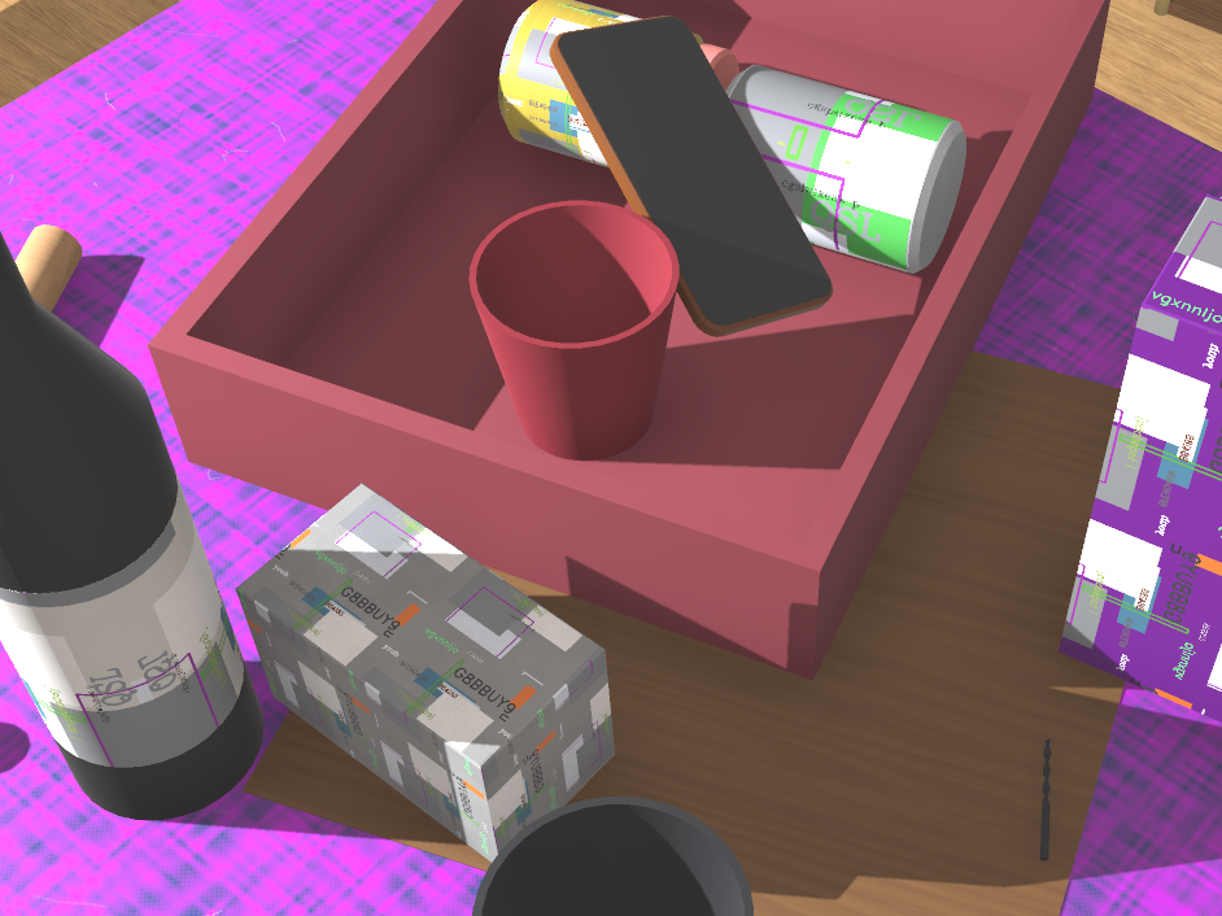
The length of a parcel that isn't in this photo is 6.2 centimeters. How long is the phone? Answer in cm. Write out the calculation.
Depth ≈ 86.0 cm
Edges: (612, 25), (773, 321)
Apparent span = √((773 − 612)² + (321 − 25)²) = 337 px
Focal length ≈ 1920 px
Real span = depth × apparent span ÷ focal length = 86.0 × 337 ÷ 1920 = 15.1 cm
